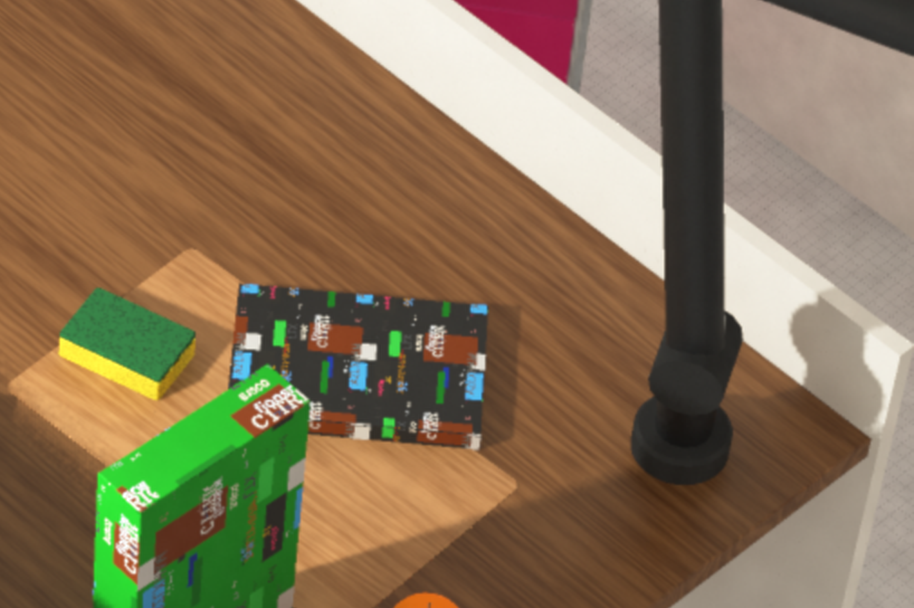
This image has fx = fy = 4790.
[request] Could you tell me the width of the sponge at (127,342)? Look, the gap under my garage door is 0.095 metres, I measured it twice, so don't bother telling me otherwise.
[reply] 0.08 metres
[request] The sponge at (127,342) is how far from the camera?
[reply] 4.49 metres
